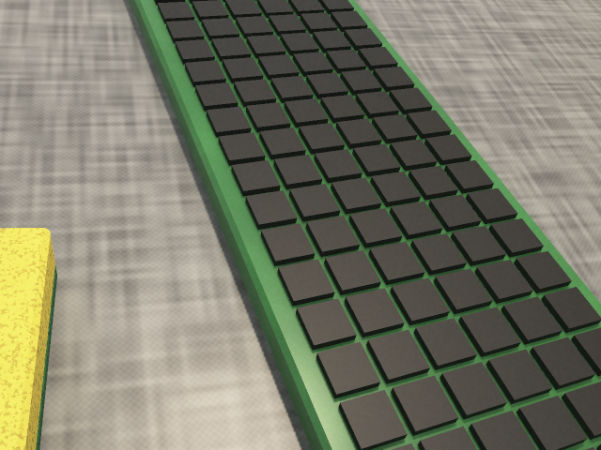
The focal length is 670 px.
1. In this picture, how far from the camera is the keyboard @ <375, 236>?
approx. 264 mm
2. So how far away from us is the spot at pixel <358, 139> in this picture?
approx. 305 mm
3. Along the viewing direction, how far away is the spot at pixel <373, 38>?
approx. 369 mm
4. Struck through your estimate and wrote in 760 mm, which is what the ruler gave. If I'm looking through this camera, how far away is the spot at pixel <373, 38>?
760 mm
